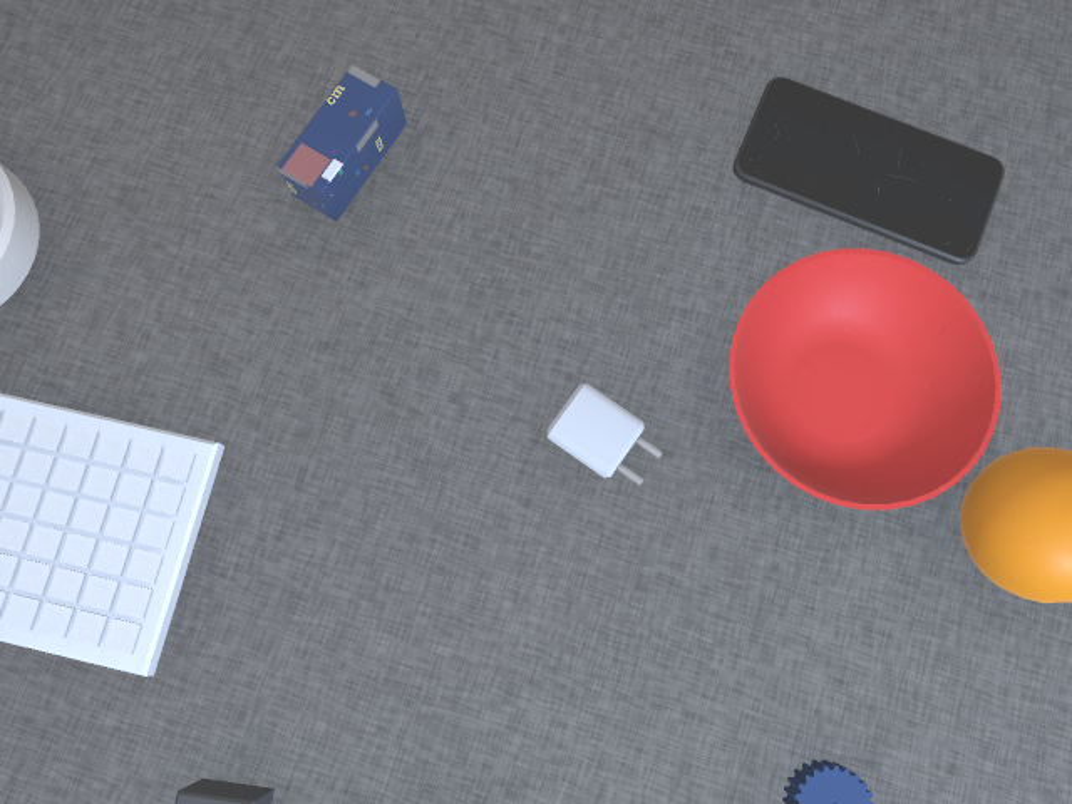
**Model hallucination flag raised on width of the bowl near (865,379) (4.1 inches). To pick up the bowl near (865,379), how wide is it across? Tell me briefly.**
Probably around 5.7 inches.

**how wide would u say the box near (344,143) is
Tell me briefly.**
1.8 inches

